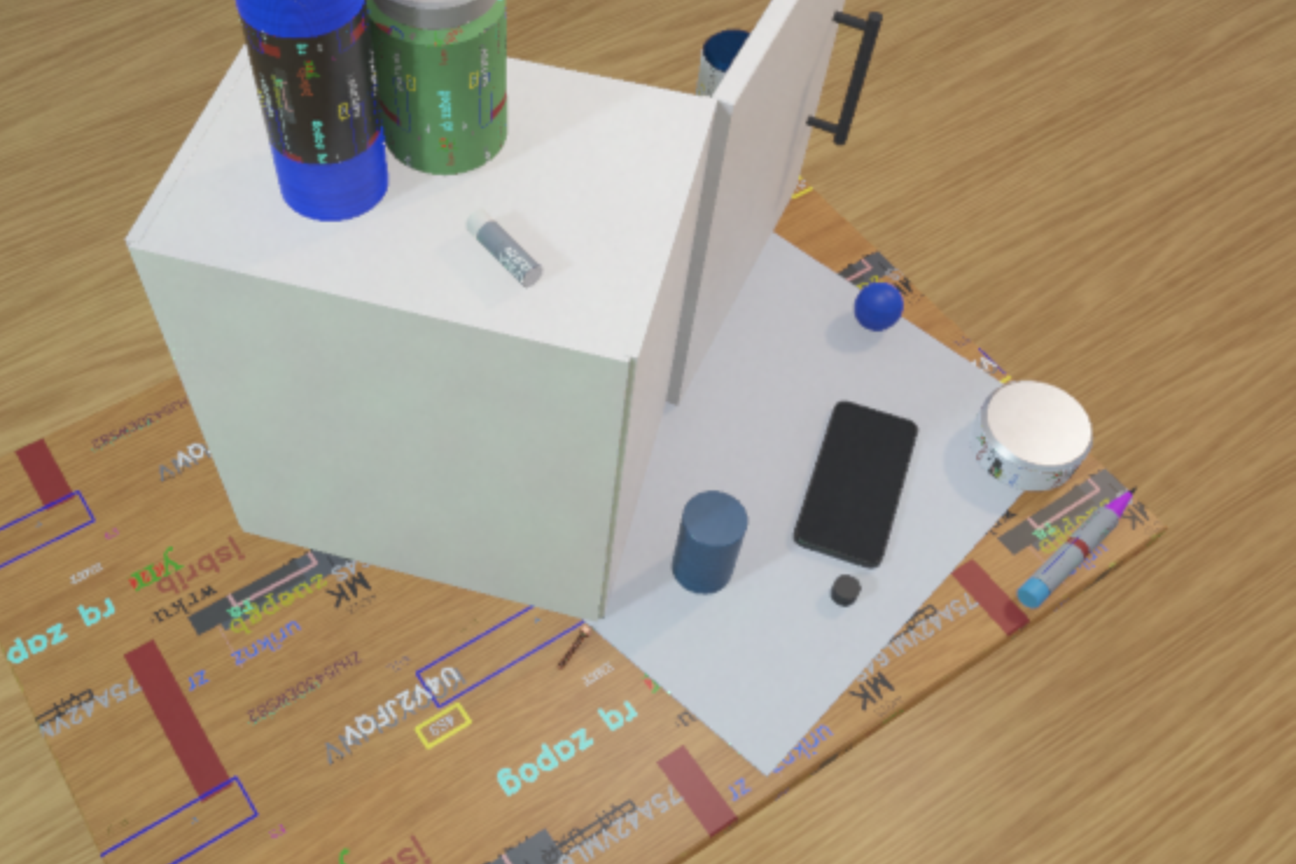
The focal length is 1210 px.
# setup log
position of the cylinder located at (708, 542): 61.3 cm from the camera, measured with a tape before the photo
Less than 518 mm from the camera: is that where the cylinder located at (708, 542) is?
No
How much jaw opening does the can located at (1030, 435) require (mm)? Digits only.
63
